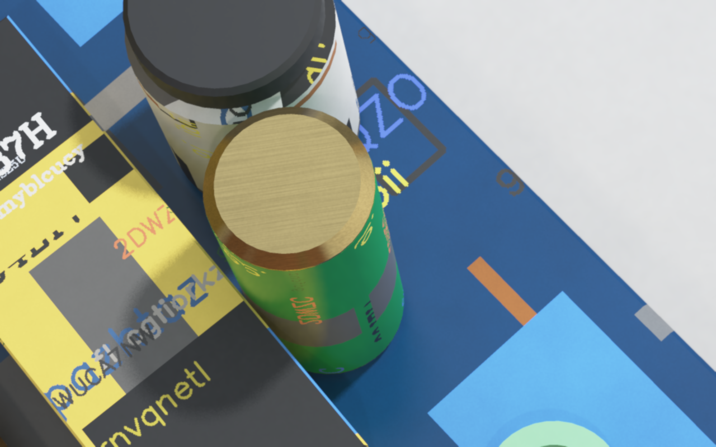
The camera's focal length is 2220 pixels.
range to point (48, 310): 730 millimeters
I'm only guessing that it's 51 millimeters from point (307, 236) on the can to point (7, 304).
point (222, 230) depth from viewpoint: 673 millimeters
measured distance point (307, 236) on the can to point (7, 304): 121 millimeters
